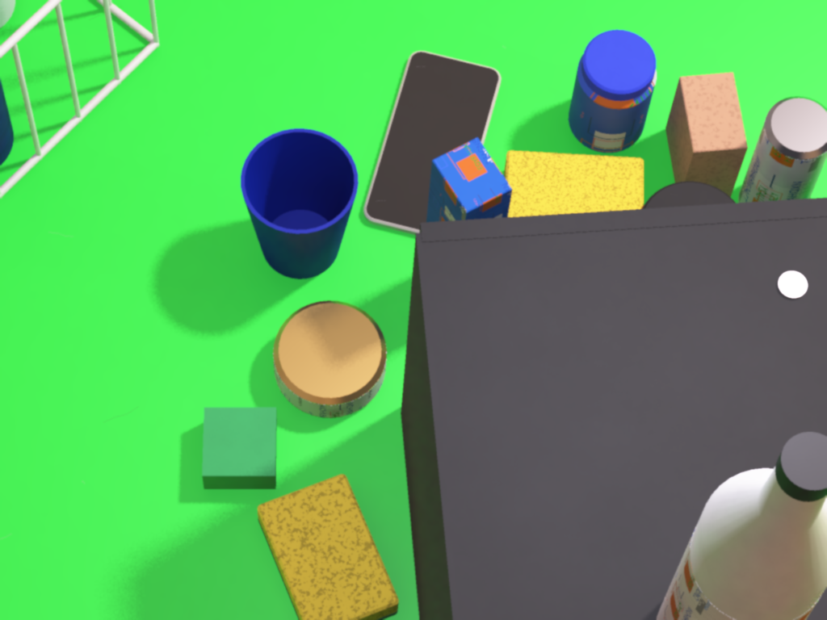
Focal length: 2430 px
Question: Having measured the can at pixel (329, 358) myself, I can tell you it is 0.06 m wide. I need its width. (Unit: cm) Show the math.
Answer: True span: about 6.0 cm (as stated)
There's nothing to calculate: the width is 6.0 cm.
